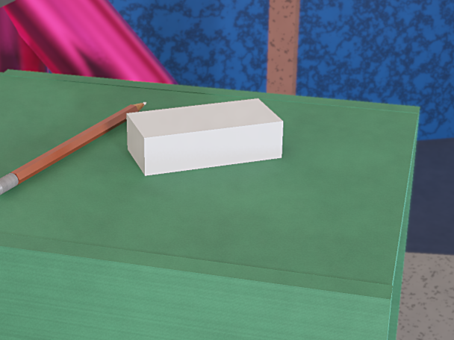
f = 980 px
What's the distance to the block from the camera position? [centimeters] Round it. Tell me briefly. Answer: It's roughly 52 cm from the lens.
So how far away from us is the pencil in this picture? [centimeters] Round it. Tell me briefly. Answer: That's 54 cm.
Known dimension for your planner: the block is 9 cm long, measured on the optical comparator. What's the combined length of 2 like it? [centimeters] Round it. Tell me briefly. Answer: That comes to 18 cm.
